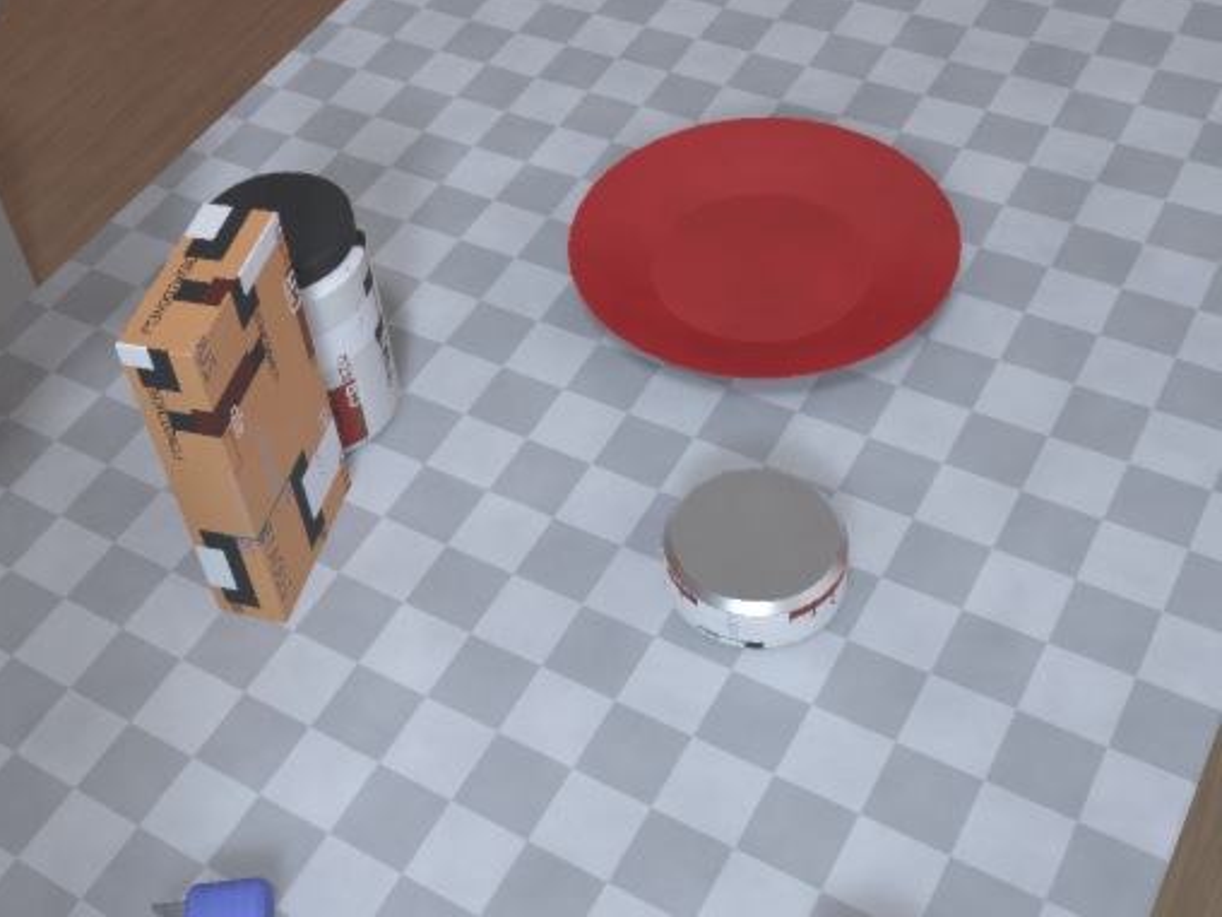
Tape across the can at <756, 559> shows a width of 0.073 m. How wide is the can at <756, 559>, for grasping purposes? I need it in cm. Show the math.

Physical size: about 7.3 cm (from the question)
There's nothing to calculate: the width is 7.3 cm.
